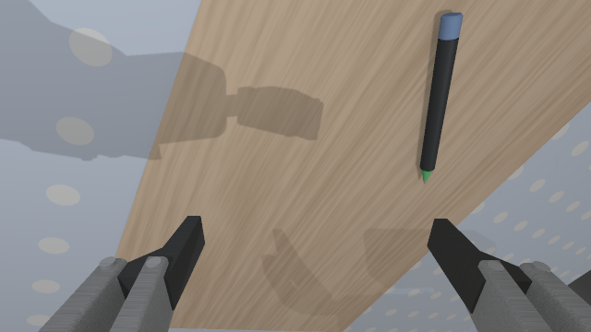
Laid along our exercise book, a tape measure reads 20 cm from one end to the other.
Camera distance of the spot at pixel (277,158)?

19.1 cm

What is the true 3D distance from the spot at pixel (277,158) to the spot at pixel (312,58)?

7 cm

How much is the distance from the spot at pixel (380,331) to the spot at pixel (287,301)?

21 cm

